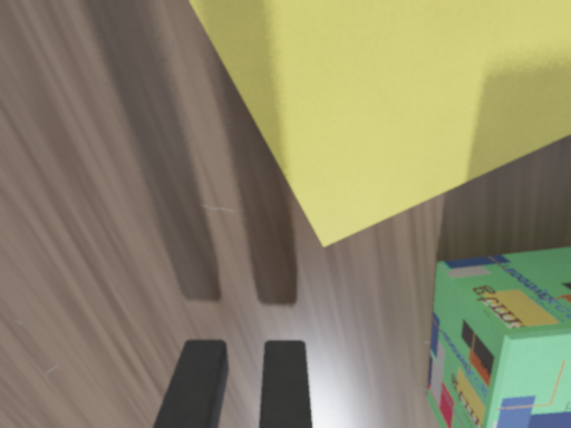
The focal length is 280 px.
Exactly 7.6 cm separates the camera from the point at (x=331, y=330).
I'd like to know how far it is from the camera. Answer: 7.6 cm
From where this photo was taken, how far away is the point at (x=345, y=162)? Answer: 5.3 cm
